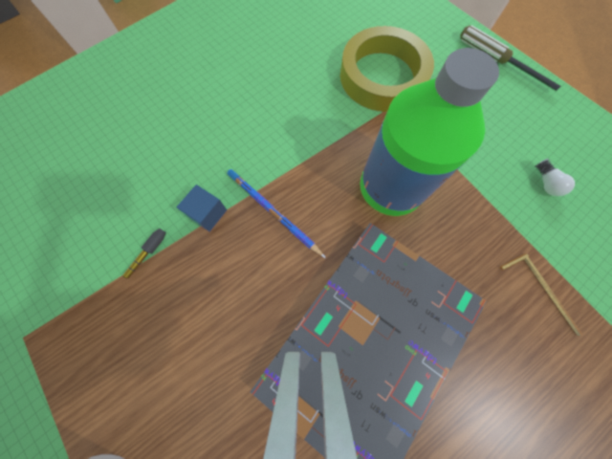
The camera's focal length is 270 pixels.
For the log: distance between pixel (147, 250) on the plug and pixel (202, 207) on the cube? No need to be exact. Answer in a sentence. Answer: The straight-line distance between pixel (147, 250) on the plug and pixel (202, 207) on the cube is 3 inches.
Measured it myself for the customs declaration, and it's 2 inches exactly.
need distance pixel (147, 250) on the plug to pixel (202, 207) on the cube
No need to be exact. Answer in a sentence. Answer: Measured point to point, pixel (147, 250) on the plug and pixel (202, 207) on the cube are 2 inches apart.
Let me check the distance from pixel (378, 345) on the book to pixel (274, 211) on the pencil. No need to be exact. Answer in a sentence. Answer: Between pixel (378, 345) on the book and pixel (274, 211) on the pencil, the distance is 5 inches.
